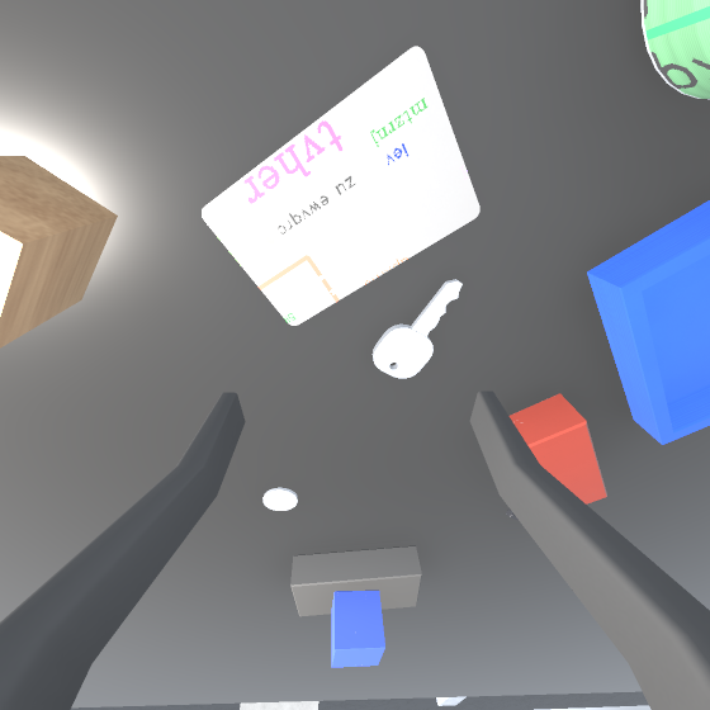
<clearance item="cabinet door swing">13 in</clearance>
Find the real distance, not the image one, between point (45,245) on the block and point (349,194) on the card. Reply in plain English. roughly 3.5 in
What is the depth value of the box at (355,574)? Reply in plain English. Somewhere near 8.8 in.
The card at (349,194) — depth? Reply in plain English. Roughly 4.4 in from the viewpoint.
